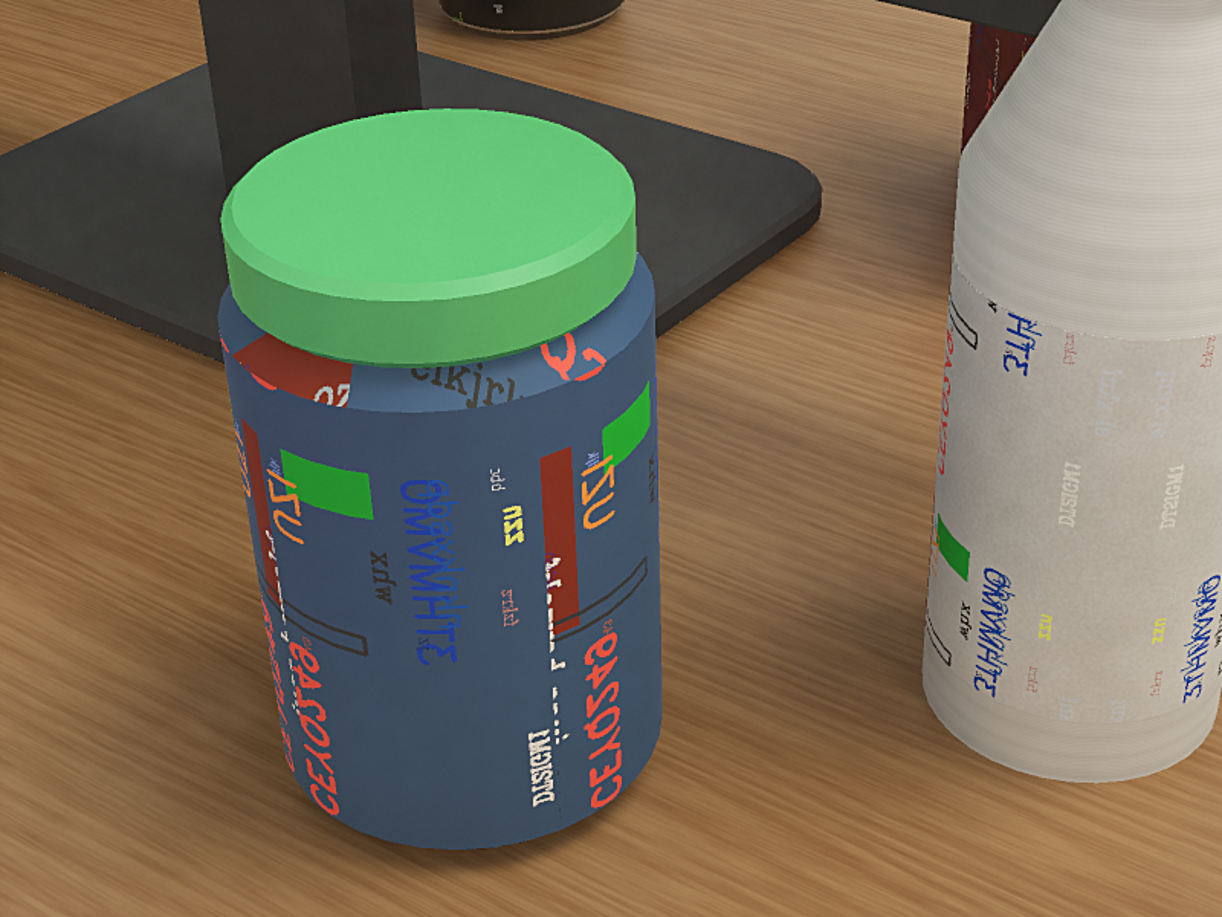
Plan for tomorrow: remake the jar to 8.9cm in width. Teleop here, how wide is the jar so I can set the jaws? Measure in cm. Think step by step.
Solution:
Distance: about 34.8 cm
Edges: (248, 510), (657, 447)
Apparent span = sqrt((657 - 248)^2 + (510 - 447)^2) = 414 px
Focal length: about 2030 px
Real span = distance * apparent span / focal length = 34.8 * 414 / 2030 = 7.1 cm
